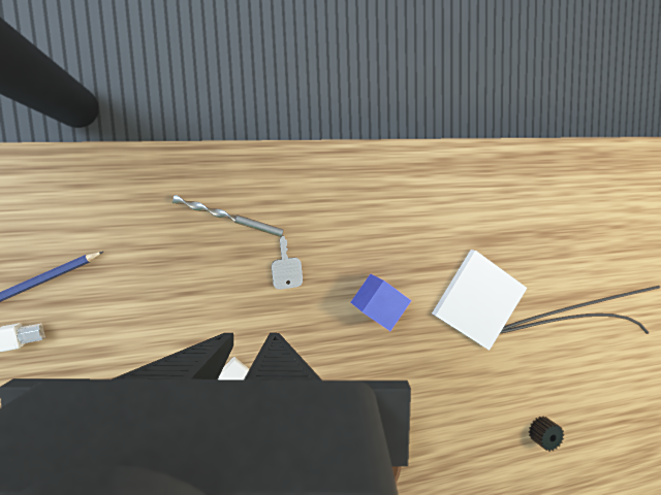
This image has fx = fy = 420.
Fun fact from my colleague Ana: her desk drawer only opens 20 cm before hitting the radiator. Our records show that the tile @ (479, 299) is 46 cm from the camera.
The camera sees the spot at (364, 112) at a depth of 114.6 cm.
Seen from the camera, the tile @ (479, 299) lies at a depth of 46 cm.
